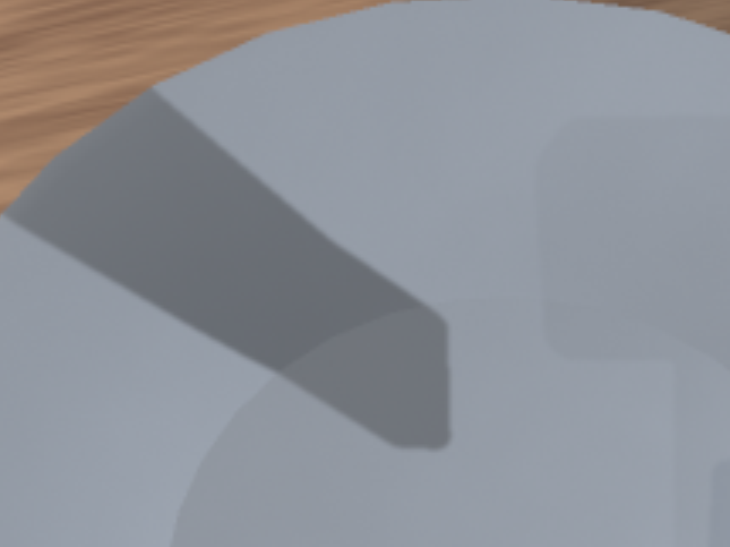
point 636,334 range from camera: 203 mm
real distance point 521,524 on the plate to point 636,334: 40 mm
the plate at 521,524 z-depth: 214 mm
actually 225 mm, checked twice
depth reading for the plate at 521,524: 225 mm
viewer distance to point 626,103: 196 mm
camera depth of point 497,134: 202 mm
